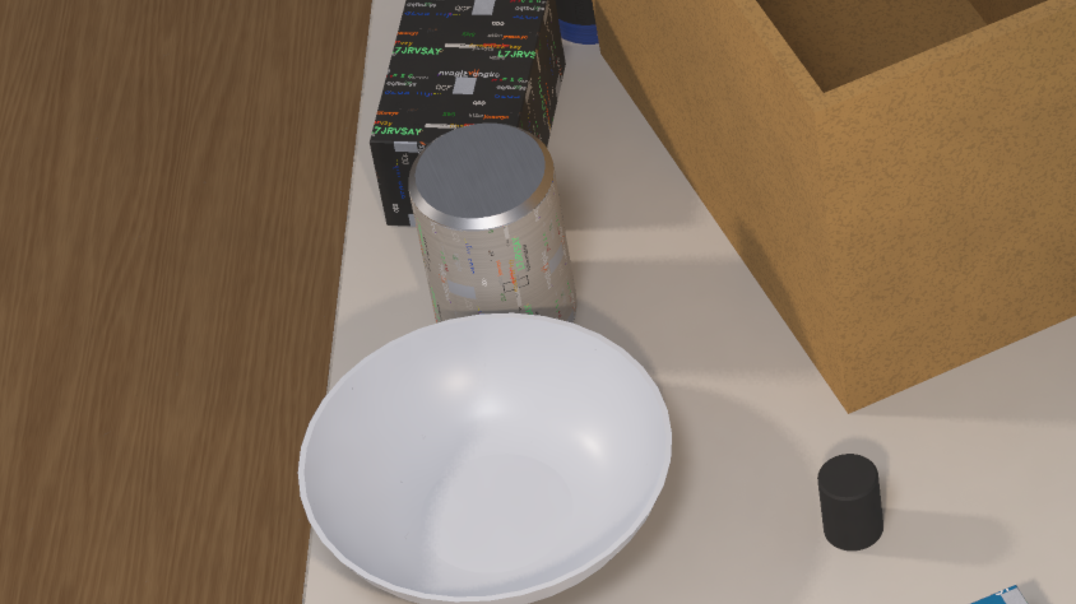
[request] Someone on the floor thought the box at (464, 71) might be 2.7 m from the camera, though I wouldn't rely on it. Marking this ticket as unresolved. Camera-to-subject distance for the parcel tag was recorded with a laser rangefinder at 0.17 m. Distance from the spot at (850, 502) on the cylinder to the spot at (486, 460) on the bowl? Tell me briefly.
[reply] Somewhere around 0.2 m.
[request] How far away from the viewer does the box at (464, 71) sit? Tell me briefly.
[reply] Roughly 2.51 m.
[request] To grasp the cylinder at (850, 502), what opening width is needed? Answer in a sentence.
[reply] I'd put it at 0.03 m.
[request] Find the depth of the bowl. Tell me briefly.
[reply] Looks like 2.41 m.
